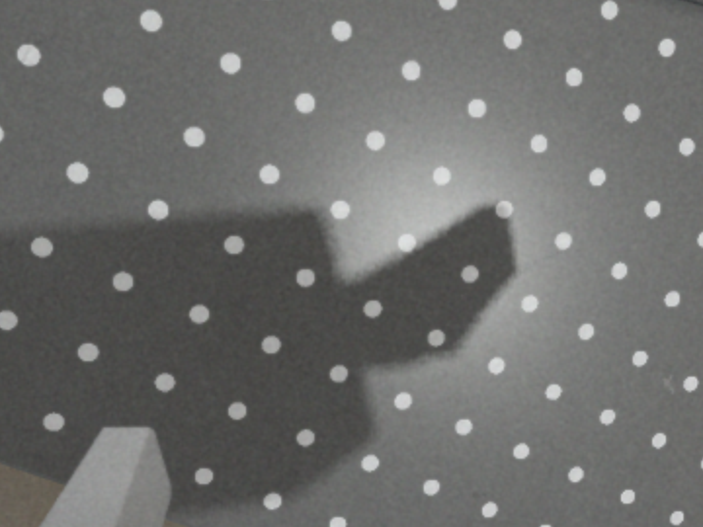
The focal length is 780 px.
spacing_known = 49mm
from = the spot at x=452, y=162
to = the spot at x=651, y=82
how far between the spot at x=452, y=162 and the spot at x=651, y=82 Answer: 49mm
